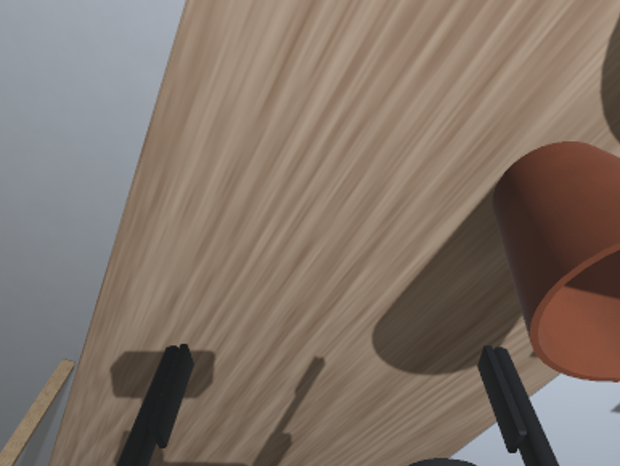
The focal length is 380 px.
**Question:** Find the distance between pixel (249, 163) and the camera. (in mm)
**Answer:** 198

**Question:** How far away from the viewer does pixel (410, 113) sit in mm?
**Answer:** 176

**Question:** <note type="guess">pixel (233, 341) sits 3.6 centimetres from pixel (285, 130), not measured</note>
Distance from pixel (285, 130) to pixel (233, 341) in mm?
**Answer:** 178

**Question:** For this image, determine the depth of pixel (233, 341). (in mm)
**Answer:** 295

